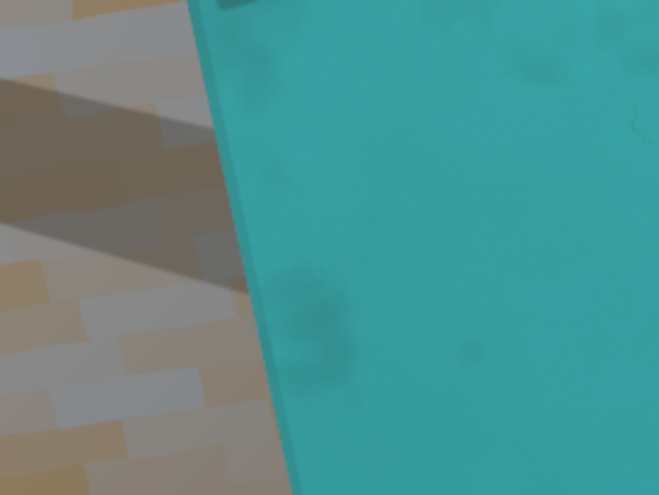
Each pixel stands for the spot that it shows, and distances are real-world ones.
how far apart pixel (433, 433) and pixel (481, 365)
Roughly 1.3 centimetres
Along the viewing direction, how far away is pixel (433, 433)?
Roughly 20.1 centimetres
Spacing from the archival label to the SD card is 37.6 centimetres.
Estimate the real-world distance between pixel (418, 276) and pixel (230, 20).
Roughly 4.5 centimetres
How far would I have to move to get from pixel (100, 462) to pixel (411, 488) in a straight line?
Roughly 81.4 centimetres
